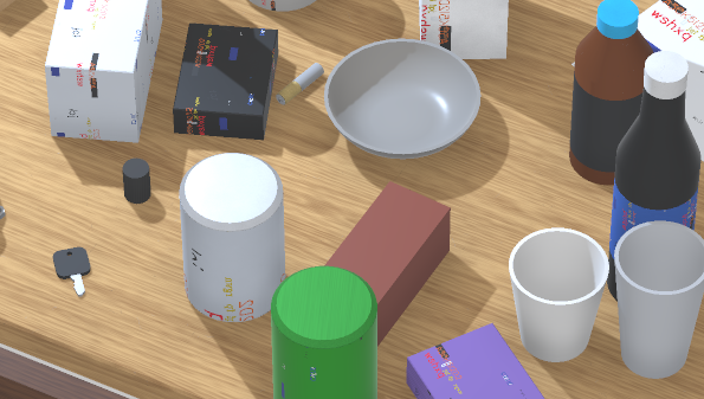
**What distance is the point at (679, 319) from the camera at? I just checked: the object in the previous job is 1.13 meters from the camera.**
roughly 2.63 meters

